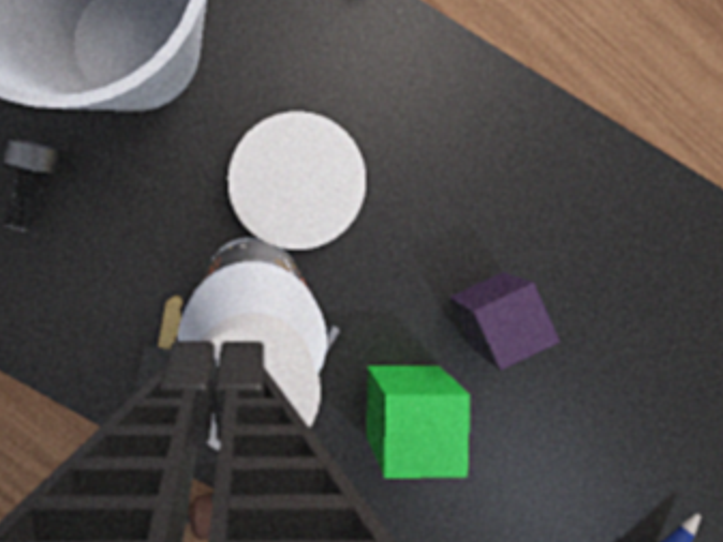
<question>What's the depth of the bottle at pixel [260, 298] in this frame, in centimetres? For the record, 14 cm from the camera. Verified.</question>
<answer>14 cm</answer>
